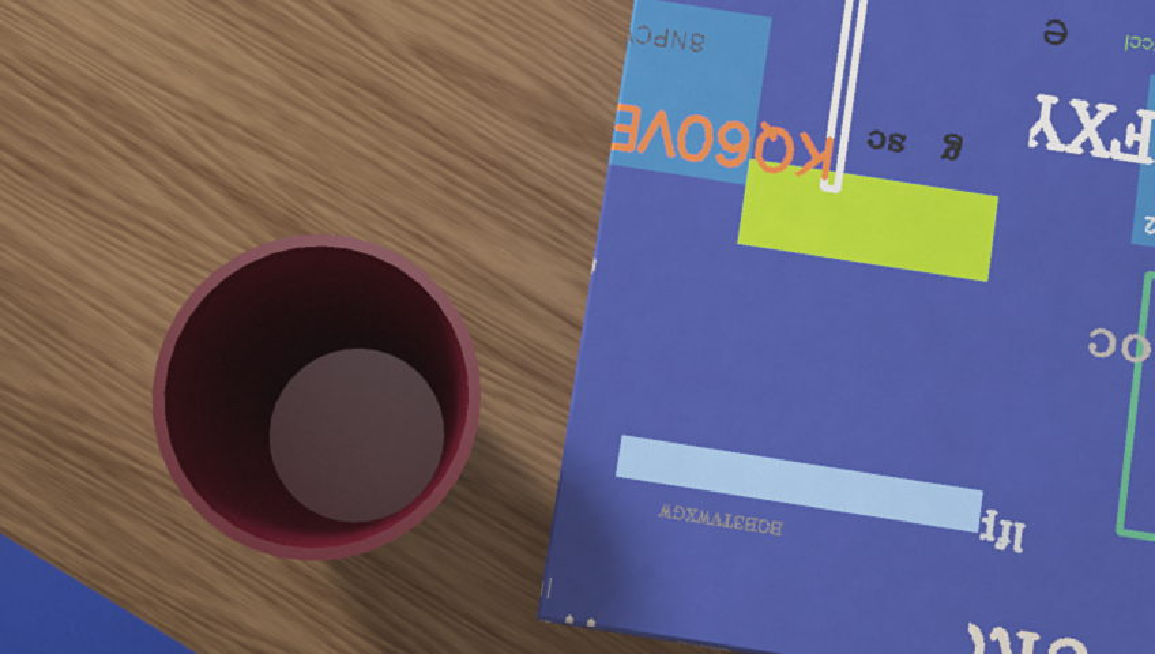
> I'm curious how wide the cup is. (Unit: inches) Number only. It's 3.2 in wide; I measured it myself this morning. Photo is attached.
3.2
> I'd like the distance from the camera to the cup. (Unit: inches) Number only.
23.5
